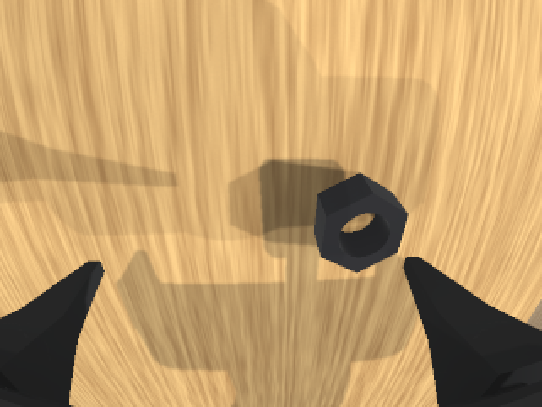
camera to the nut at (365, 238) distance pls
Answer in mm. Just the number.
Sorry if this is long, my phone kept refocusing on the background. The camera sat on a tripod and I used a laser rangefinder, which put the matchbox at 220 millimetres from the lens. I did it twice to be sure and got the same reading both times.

139

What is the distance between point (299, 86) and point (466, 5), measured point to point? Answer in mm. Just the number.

72

